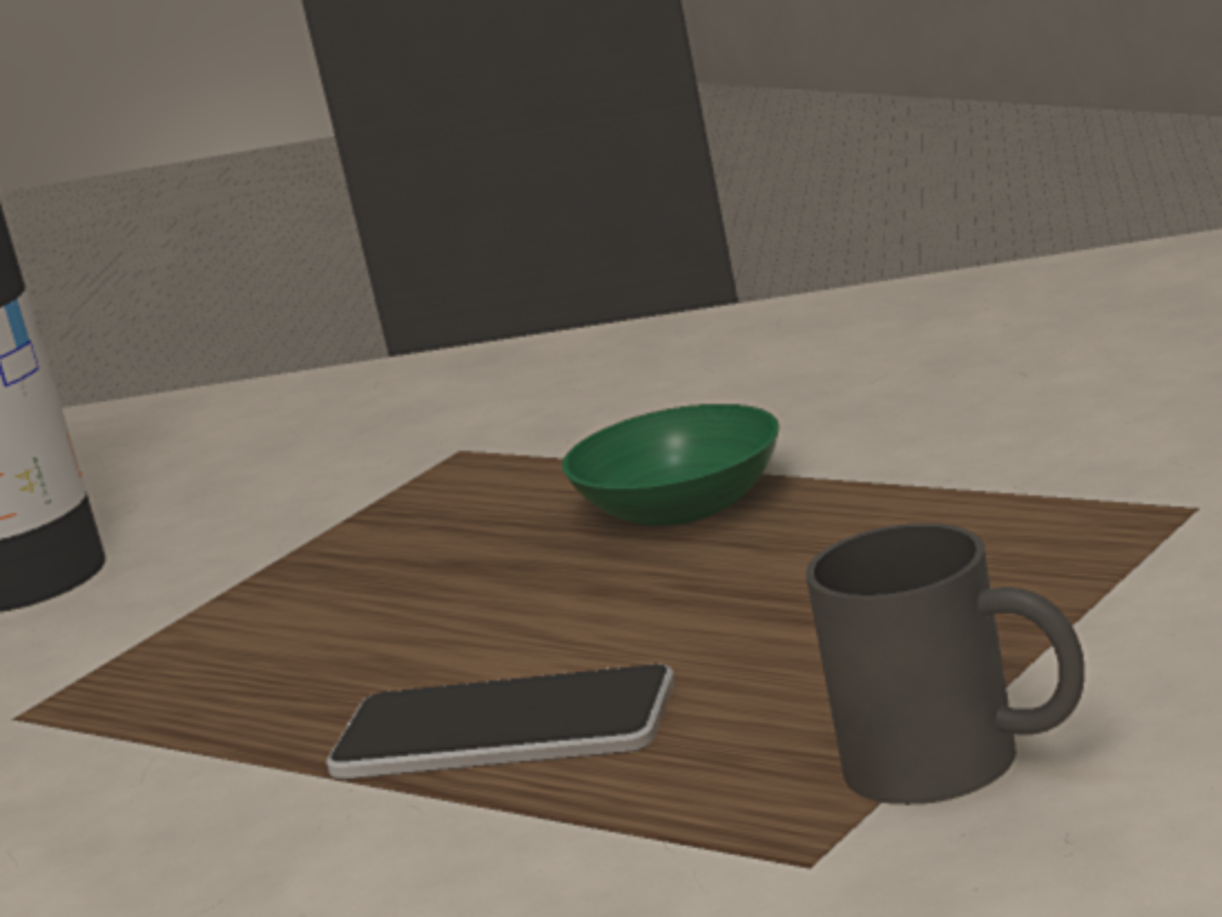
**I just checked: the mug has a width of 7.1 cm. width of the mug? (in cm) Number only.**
7.1

